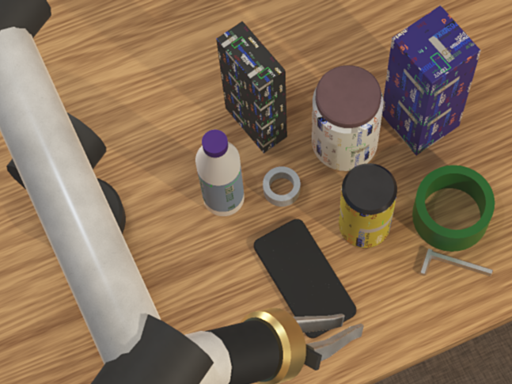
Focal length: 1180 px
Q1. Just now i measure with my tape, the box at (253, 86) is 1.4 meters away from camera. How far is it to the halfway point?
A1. That comes to 0.7 meters.

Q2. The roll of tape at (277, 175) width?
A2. 0.05 meters

